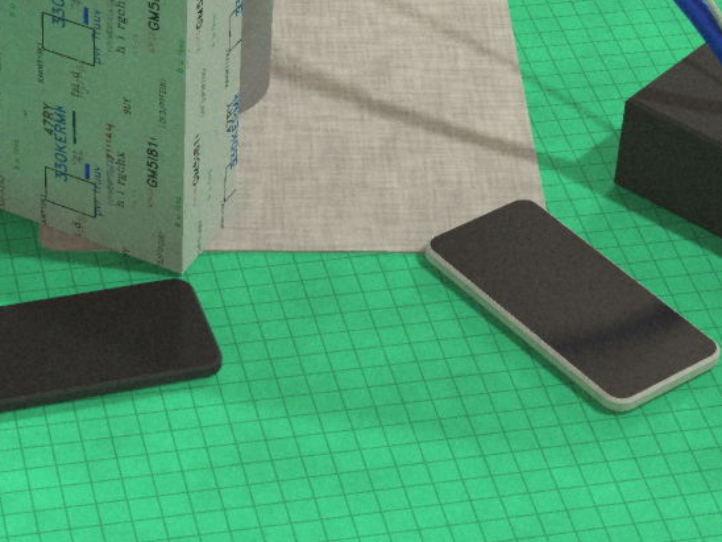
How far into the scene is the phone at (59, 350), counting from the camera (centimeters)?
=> Estimated at 133 centimeters.
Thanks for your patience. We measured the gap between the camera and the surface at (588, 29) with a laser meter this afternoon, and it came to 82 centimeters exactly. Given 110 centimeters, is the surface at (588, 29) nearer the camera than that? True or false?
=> True
